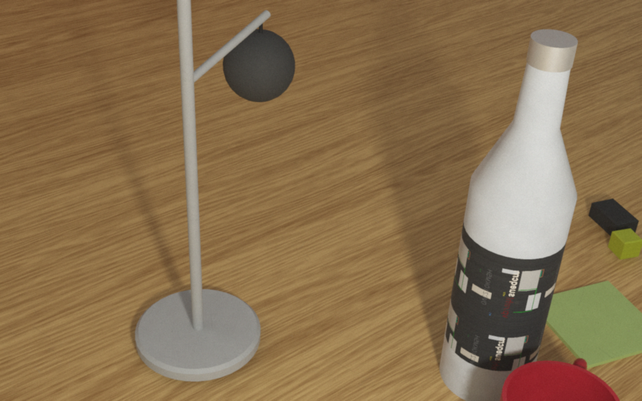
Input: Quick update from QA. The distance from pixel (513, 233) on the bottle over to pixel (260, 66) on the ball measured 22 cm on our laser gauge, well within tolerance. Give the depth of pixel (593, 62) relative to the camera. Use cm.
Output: 124.5cm.
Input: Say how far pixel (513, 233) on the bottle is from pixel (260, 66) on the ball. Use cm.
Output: 22cm.
